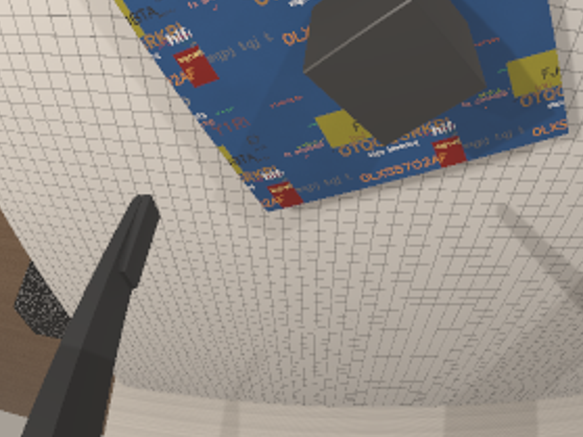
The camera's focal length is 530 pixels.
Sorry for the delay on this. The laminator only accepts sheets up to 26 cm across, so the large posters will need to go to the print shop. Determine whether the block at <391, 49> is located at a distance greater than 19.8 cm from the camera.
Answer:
No.
